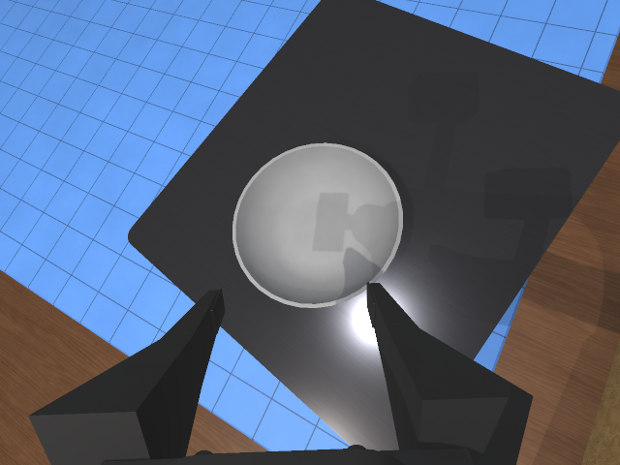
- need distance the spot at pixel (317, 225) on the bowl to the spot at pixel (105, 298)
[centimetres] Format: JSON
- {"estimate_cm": 22.1}
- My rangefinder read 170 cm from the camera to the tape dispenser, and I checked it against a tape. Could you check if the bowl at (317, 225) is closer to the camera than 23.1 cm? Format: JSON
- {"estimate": false}
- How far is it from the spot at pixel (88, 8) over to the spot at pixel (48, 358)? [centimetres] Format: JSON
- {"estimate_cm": 103.5}
